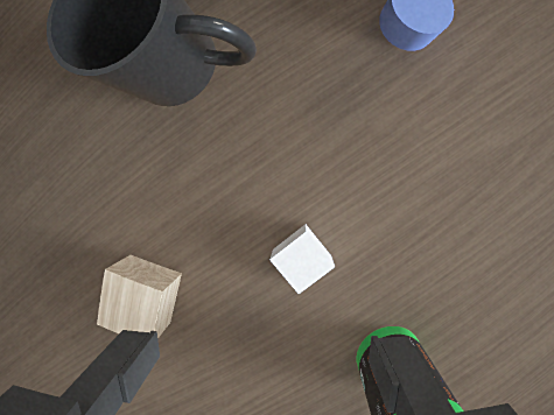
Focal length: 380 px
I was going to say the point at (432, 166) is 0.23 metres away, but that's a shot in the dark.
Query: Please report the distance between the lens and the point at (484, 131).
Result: 0.254 metres
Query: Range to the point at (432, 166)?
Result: 0.26 metres
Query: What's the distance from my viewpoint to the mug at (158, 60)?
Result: 0.174 metres
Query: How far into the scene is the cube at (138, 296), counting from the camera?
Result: 0.238 metres
